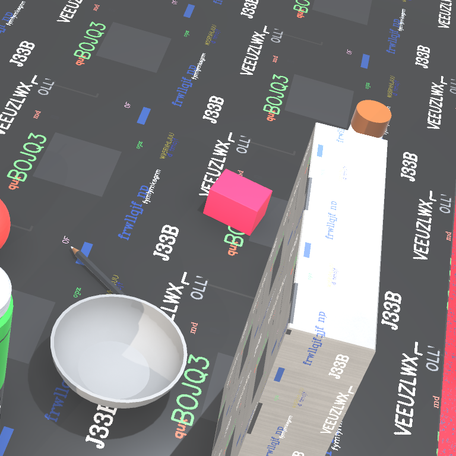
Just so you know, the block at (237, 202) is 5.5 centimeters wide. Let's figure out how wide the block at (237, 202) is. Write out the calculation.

True span ≈ 5.5 cm (given)
So the width is 5.5 cm.
